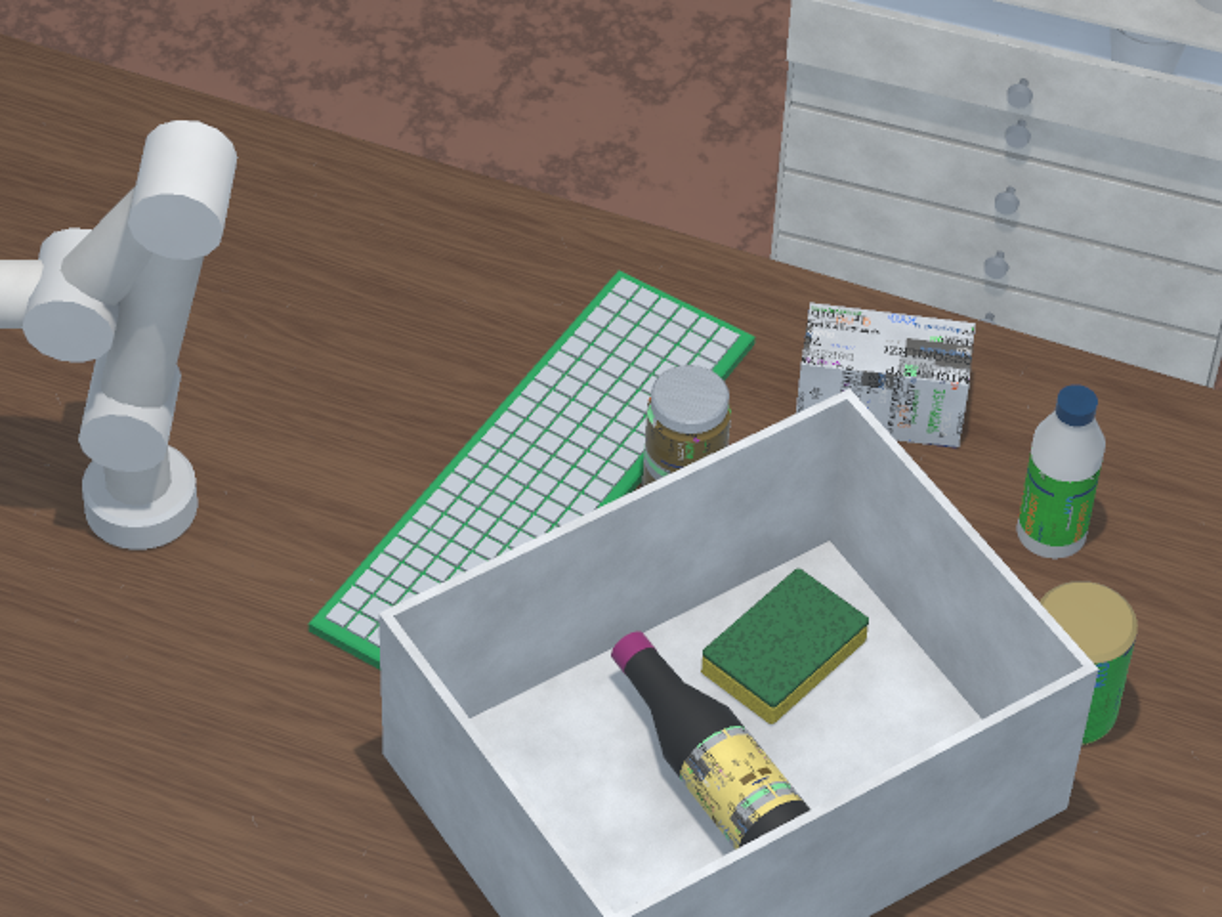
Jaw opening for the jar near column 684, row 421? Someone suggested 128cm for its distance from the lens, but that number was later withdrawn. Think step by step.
Depth ≈ 268.7 cm
Edge pixels: (646, 424), (727, 429)
Span in the image = √((727 - 646)² + (429 - 424)²) = 81 px
Focal length ≈ 3580 px
Actual span = depth × span in the image / focal length = 268.7 × 81 / 3580 = 6.1 cm
